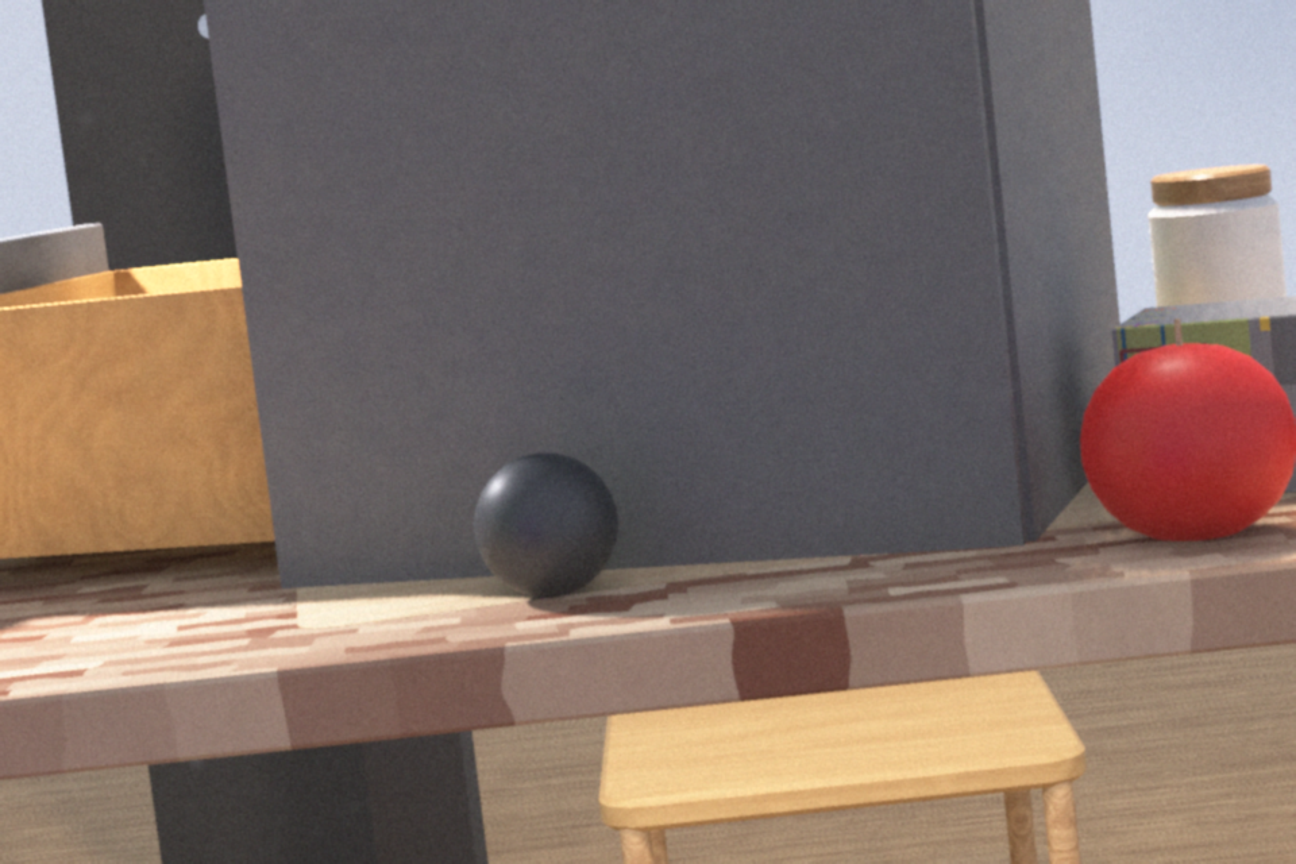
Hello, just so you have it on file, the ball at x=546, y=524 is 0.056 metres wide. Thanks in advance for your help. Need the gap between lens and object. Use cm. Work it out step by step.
Real size ≈ 5.6 cm (as stated)
Endpoints: (474, 524), (617, 524)
Apparent size = 617 - 474 = 143 px
Focal length ≈ 2800 px
Depth = focal length * real size / apparent size = 2800 * 5.6 / 143 = 109.7 cm
